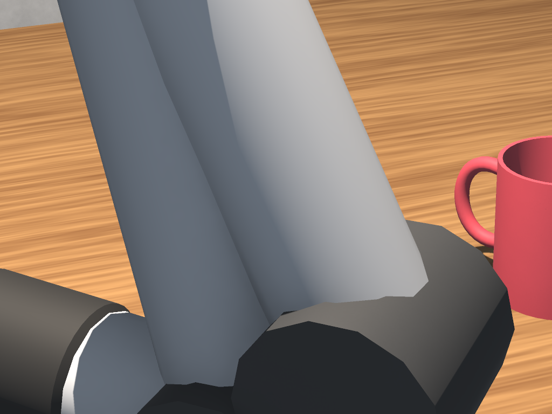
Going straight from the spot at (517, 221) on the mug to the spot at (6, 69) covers 26.8 inches.
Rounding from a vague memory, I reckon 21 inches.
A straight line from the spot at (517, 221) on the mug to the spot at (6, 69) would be 26.8 inches long.
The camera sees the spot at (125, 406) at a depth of 18.2 inches.
